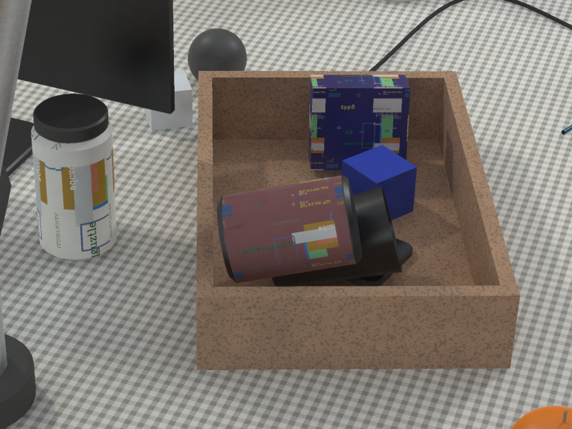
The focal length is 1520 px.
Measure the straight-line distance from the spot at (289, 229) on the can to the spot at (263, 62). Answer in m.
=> 0.513 metres
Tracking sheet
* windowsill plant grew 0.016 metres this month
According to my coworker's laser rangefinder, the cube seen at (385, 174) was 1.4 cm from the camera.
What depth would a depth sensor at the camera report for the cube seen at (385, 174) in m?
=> That 1.4 cm doesn't fit this picture. I'd estimate 1.412 metres.
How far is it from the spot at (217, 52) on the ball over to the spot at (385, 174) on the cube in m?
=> 0.289 metres
